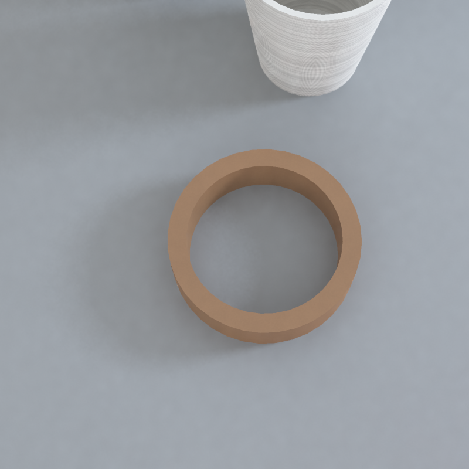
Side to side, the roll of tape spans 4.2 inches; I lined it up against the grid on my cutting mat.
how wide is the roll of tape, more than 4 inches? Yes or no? yes
